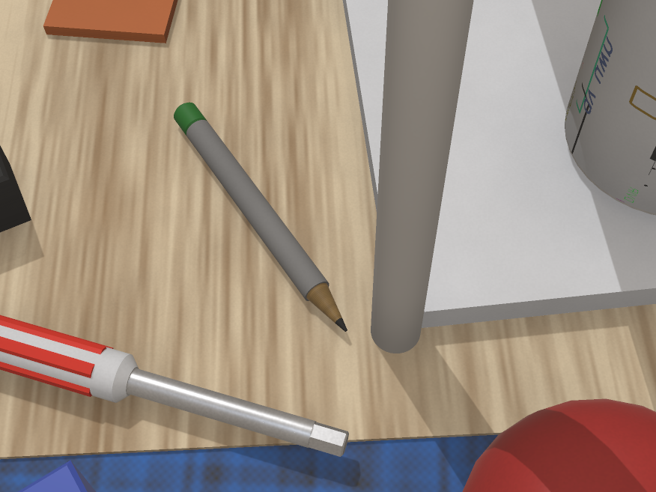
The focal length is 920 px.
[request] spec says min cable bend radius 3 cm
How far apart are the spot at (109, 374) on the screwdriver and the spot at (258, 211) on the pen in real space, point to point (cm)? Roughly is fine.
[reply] 7 cm
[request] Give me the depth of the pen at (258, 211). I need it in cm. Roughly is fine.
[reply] Depth: 30 cm.
